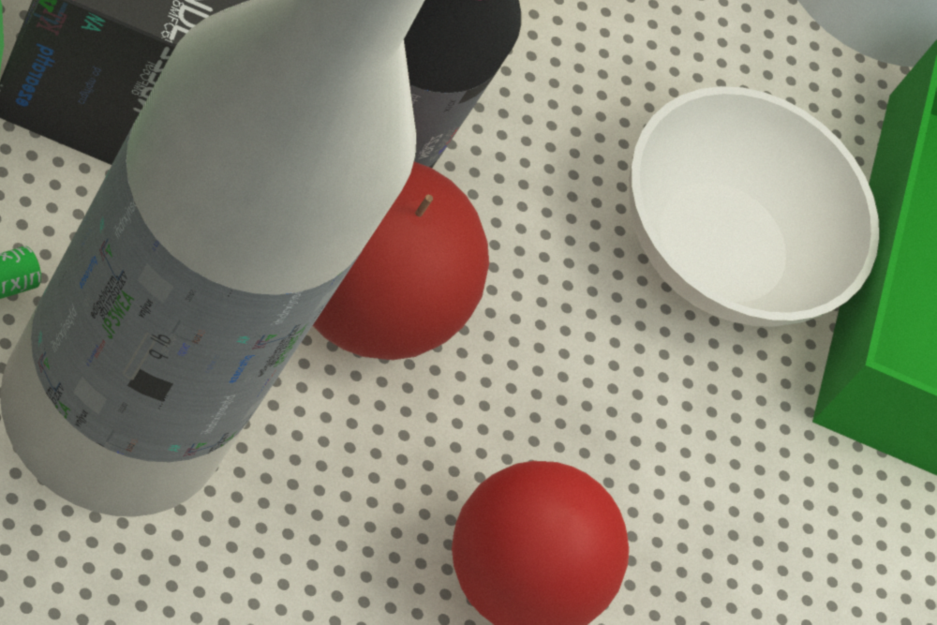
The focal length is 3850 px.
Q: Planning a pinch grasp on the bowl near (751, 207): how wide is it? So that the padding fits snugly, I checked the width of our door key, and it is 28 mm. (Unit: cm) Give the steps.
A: Distance: about 132.5 cm
Edges: (655, 113), (843, 302)
Apparent size = sqrt((843 - 655)^2 + (302 - 113)^2) = 267 px
True size = distance * apparent size / focal length = 132.5 * 267 / 3850 = 9.2 cm
